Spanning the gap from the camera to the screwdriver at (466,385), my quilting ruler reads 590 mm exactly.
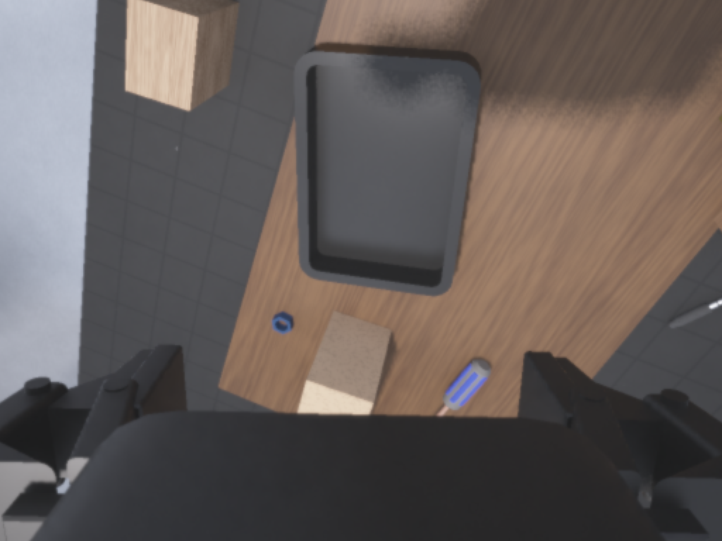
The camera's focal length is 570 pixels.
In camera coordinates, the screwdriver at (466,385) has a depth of 590 mm.
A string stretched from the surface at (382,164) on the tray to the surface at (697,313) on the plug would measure 306 mm.
